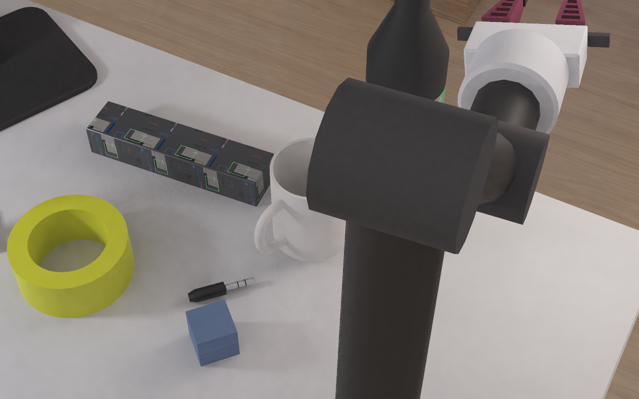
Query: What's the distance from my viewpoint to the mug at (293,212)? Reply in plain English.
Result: It's 38.8 inches away.
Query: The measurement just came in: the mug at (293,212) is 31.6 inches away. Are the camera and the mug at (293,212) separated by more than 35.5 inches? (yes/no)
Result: no
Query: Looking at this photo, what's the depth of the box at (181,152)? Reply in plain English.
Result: That's 34.7 inches.
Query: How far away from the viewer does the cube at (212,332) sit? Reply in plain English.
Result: Depth: 30.1 inches.
